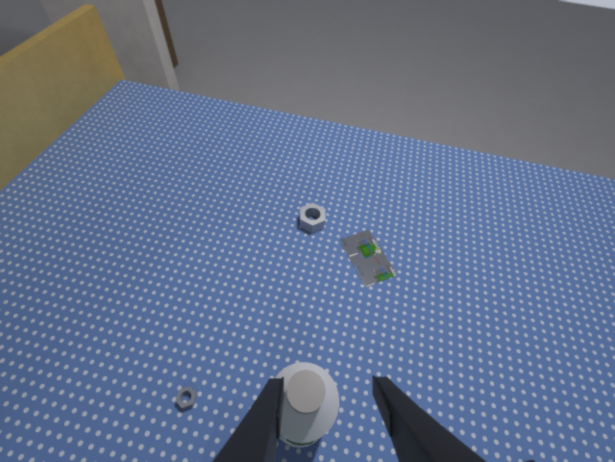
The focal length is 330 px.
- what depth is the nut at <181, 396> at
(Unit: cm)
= 36.7
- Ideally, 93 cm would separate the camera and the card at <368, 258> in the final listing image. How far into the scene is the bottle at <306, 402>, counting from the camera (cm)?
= 24.9
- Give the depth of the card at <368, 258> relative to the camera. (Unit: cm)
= 49.1
